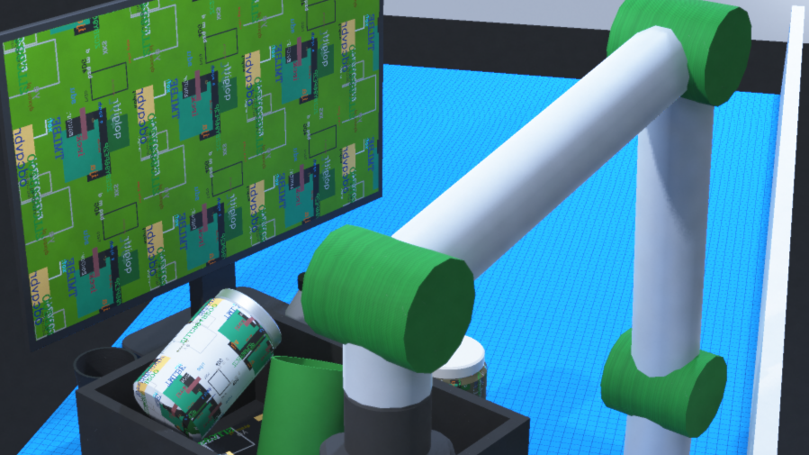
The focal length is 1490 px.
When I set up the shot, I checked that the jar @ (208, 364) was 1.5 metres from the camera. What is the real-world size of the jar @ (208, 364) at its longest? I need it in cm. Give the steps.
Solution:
Distance from the camera = 150.0 cm, as given
Edges: (158, 422), (261, 306)
Size in the image = sqrt((261 - 158)**2 + (422 - 306)**2) = 155 px
Physical size = distance from the camera * size in the image / focal length = 150.0 * 155 / 1490 = 15.6 cm
